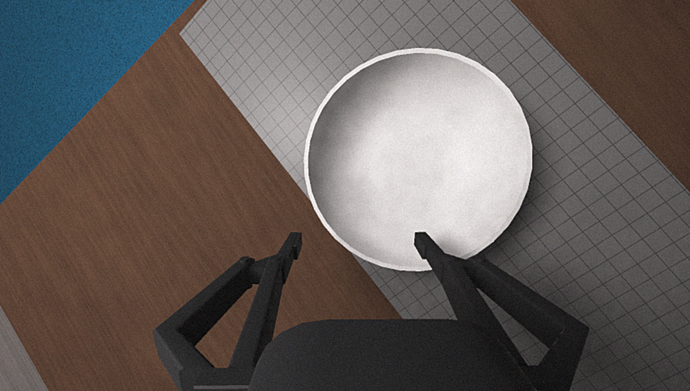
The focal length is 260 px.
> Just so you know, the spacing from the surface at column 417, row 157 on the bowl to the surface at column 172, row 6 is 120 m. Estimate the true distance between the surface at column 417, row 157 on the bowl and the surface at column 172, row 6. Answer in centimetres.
I think there's been a mix-up: it looks like 121.4cm, not 120 m.
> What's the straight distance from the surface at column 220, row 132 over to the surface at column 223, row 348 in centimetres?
About 21.9cm apart.
